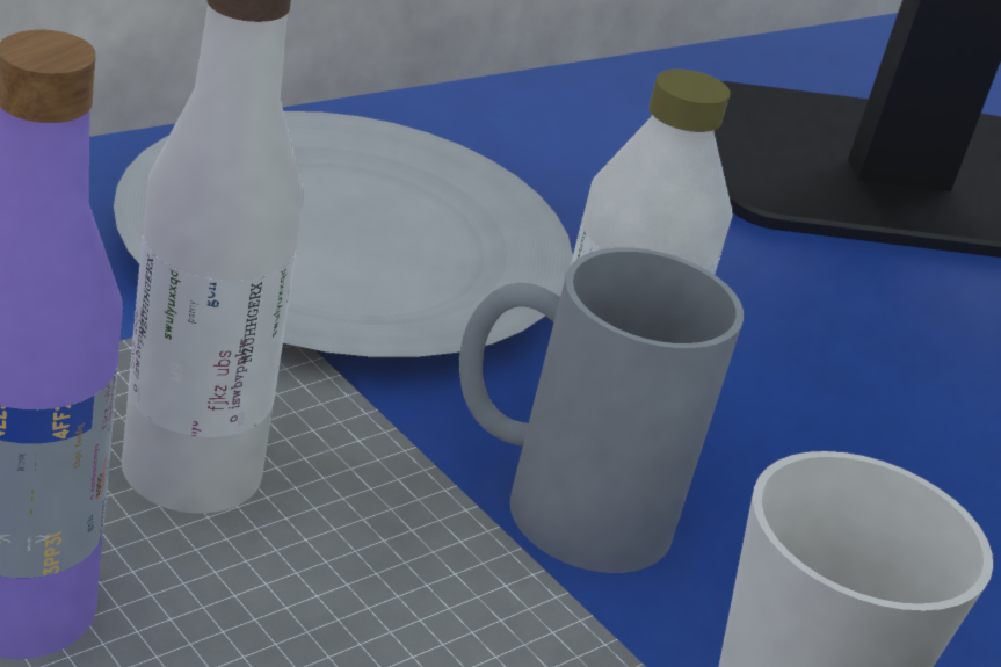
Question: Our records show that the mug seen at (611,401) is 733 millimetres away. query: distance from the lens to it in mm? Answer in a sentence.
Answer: It's 733 millimetres away.

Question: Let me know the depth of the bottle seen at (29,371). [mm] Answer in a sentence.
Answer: The camera is 616 millimetres from the bottle seen at (29,371).

